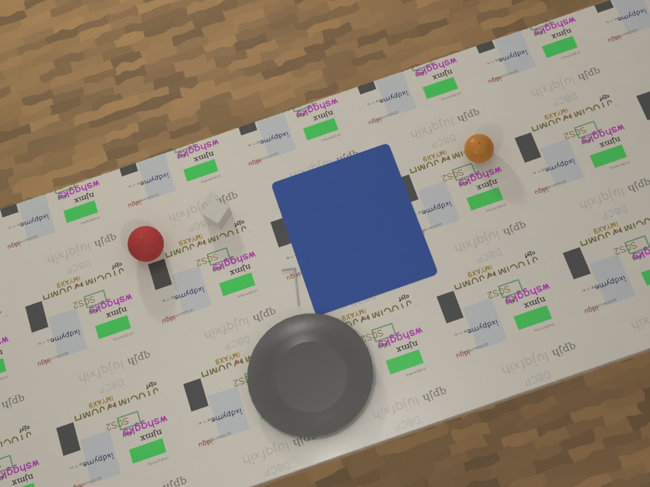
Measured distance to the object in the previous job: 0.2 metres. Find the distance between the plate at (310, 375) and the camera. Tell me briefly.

The plate at (310, 375) is at a depth of 2.7 metres.

